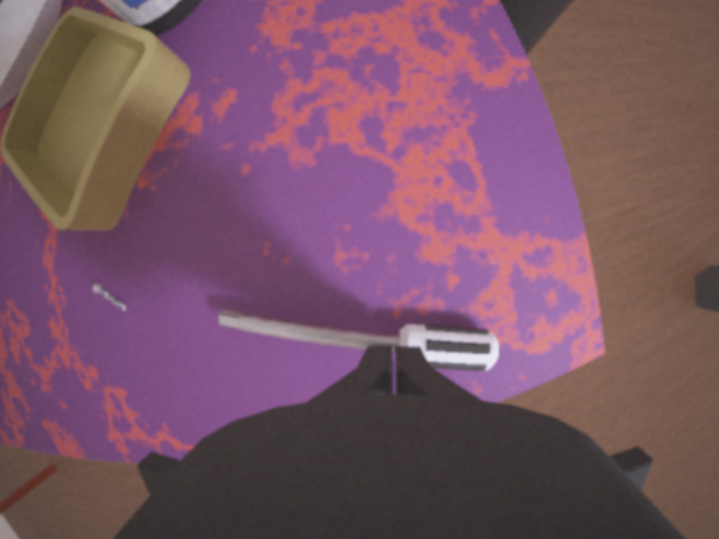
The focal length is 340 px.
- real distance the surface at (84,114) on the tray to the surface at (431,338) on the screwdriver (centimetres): 23.5
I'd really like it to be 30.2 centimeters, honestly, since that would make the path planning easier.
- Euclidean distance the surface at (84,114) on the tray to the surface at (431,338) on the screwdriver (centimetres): 23.5
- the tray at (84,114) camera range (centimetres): 14.4
